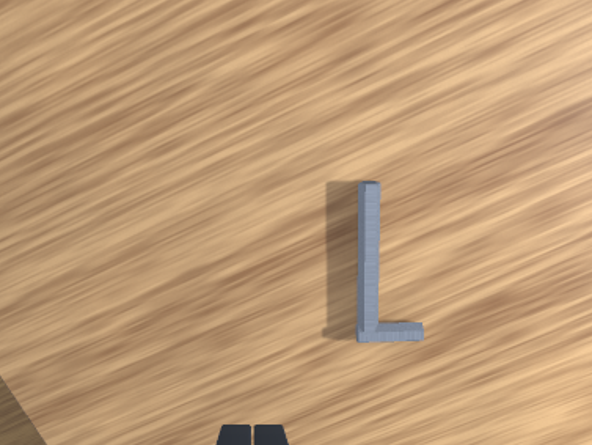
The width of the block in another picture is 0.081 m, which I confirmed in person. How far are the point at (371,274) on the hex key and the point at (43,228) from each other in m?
0.149
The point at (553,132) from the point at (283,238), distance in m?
0.124
